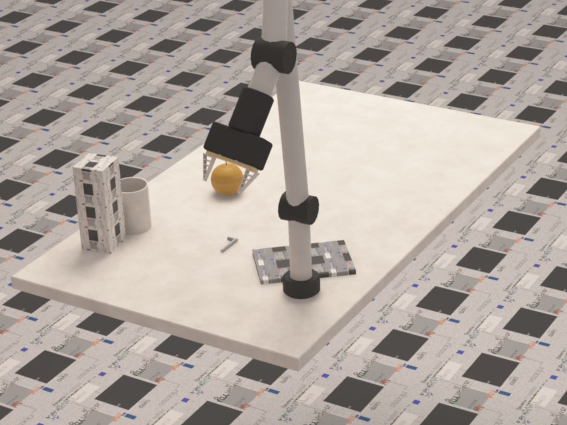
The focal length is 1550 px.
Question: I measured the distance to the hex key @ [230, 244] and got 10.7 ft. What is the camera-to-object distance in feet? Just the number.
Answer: 10.7

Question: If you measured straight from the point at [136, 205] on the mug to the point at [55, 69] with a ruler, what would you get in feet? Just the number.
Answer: 11.6

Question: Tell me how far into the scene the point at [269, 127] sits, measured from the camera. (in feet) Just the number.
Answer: 12.5

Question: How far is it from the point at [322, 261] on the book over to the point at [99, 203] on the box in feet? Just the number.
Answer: 1.6

